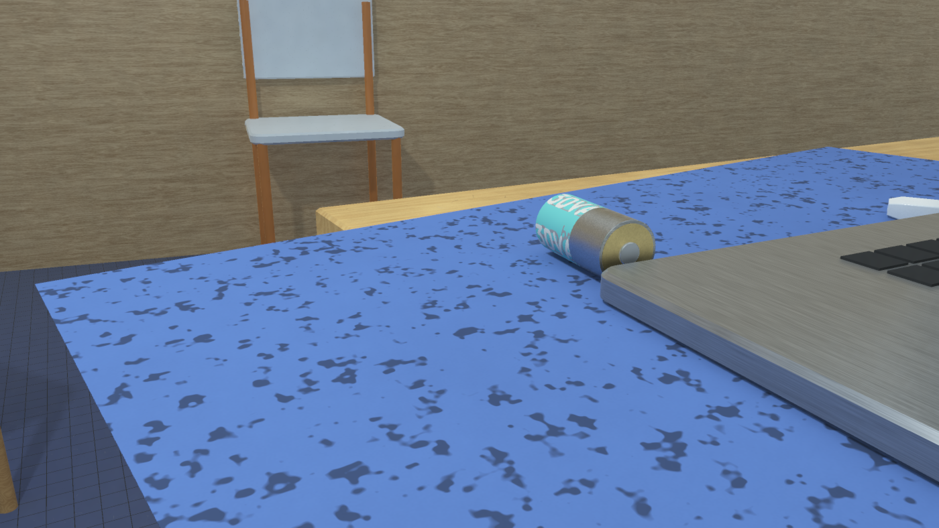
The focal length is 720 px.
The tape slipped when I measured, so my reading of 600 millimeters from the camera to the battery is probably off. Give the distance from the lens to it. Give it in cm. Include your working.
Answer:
Physical span ≈ 2.5 cm
Opposite edges: (583, 267), (606, 208)
Span in pixels = sqrt((606 - 583)^2 + (267 - 208)^2) = 63 px
Distance = focal length * physical span / span in pixels = 720 * 2.5 / 63 = 28.6 cm
